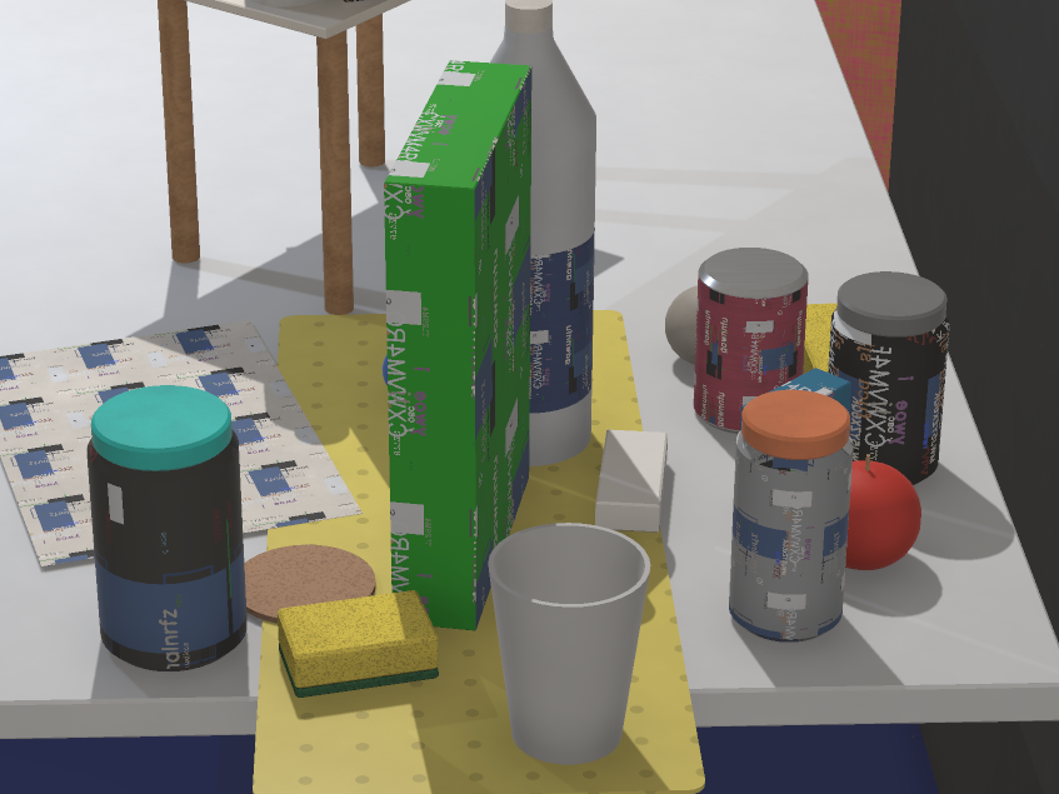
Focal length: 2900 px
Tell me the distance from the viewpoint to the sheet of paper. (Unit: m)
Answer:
Approximately 2.04 metres.
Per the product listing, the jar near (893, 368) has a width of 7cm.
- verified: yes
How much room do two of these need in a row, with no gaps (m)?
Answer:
That comes to 0.14 metres.
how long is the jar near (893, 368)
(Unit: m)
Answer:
0.12 metres end to end.
